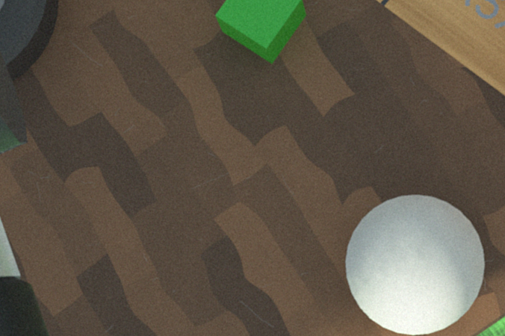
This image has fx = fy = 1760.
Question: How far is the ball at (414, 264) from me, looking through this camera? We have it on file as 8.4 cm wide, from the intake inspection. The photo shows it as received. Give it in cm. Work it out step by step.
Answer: Physical size ≈ 8.4 cm (as stated)
Edge pixels: (346, 264), (484, 264)
Size in the image = 484 - 346 = 138 px
Distance from the camera = focal length × physical size / size in the image = 1760 × 8.4 / 138 = 107.1 cm
